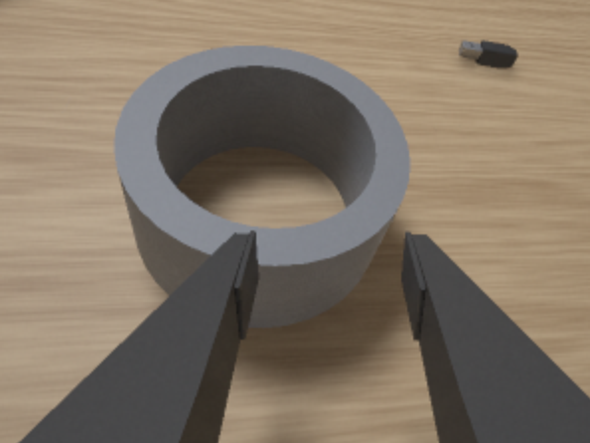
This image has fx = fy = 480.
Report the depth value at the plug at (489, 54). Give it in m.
0.28 m or so.
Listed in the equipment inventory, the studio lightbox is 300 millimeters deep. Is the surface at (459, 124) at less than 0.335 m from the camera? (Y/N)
Y
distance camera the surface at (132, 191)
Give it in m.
I'd estimate 0.147 m.
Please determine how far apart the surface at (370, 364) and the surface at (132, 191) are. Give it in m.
That's roughly 0.102 m.
